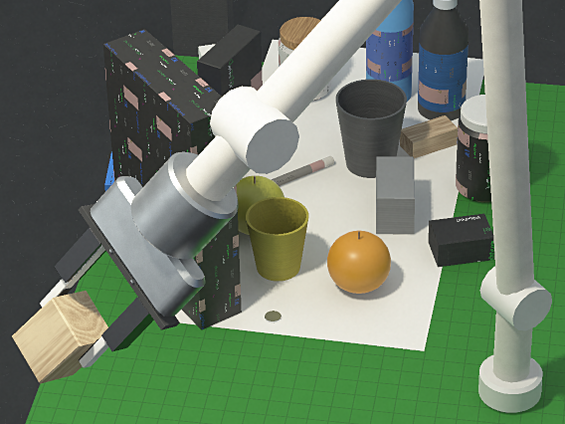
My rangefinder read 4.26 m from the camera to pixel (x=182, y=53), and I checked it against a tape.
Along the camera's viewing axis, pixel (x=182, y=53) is 4.26 m out.
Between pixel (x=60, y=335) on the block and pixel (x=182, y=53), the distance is 2.41 m.
